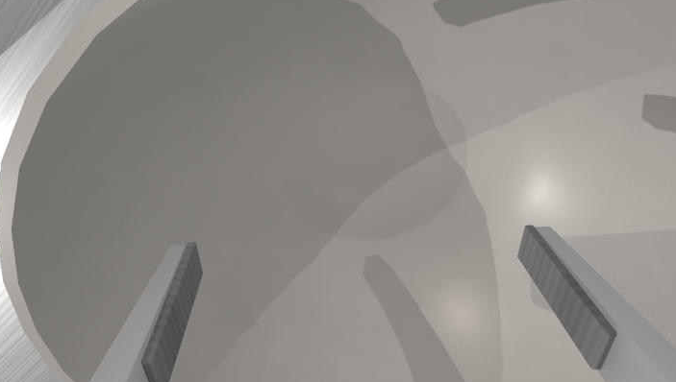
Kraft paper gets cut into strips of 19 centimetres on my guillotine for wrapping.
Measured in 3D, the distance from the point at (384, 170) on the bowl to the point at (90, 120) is 10.7 centimetres.
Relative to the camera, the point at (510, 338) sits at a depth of 17.3 centimetres.
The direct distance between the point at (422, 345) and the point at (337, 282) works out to 4.5 centimetres.
